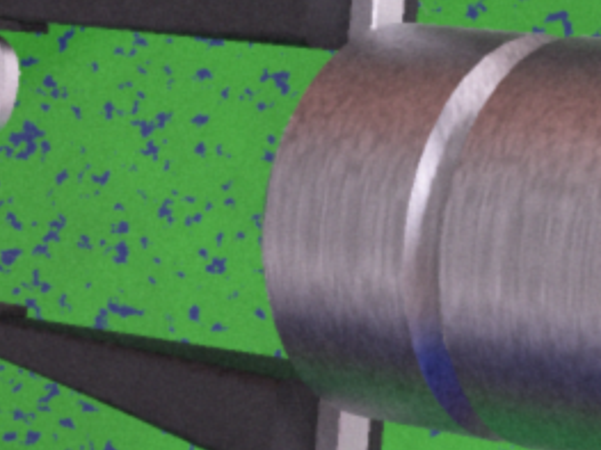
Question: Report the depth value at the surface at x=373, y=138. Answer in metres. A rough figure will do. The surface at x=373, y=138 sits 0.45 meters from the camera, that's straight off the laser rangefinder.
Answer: The depth is 0.45 meters.

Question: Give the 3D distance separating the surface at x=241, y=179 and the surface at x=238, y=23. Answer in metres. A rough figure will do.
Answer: I get 0.39 meters.

